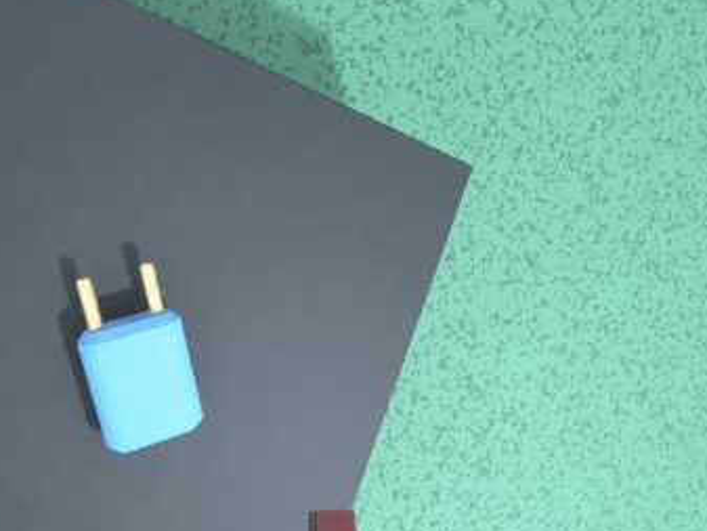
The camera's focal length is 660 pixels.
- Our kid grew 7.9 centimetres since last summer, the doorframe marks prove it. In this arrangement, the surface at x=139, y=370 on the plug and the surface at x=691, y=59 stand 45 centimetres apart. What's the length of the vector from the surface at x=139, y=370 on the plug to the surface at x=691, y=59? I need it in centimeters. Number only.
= 45
